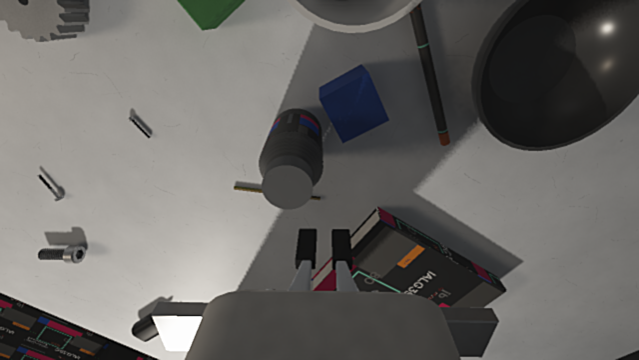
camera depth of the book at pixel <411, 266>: 0.301 m
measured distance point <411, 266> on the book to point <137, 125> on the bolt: 0.285 m
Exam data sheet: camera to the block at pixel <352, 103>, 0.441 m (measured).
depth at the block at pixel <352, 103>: 0.441 m
